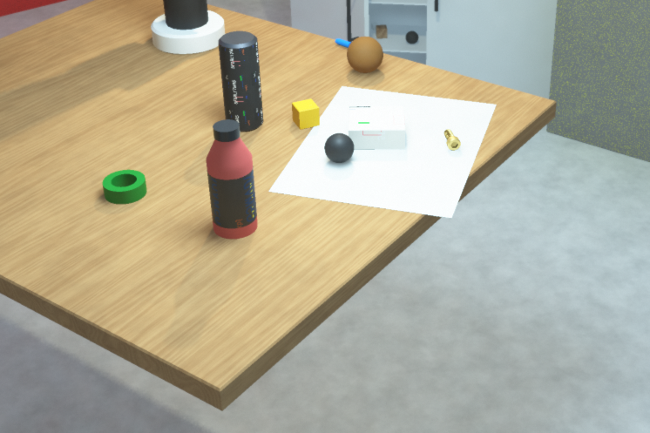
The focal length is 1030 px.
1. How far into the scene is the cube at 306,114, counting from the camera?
roughly 1.44 metres
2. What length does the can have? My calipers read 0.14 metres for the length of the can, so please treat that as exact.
0.14 metres
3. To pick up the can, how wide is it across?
roughly 0.05 metres
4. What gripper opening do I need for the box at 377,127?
roughly 0.07 metres
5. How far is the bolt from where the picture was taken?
roughly 1.38 metres
